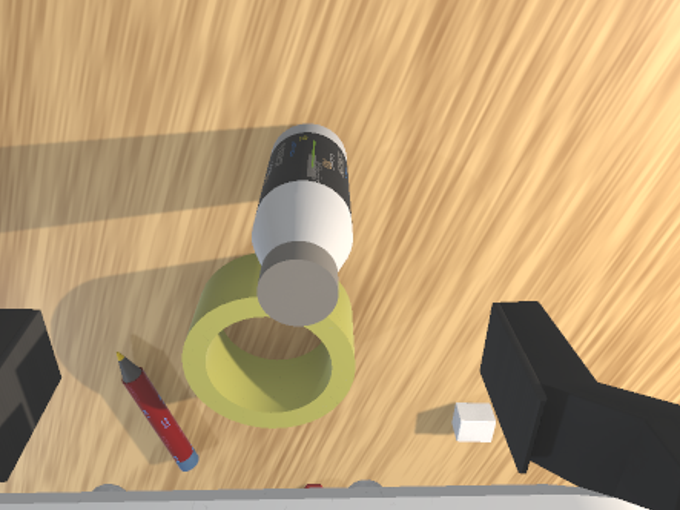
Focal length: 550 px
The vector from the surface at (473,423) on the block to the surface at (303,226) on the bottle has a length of 0.254 m.
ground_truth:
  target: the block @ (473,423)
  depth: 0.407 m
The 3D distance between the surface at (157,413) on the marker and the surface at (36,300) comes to 0.118 m.
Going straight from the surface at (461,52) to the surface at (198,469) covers 0.376 m.
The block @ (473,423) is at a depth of 0.407 m.
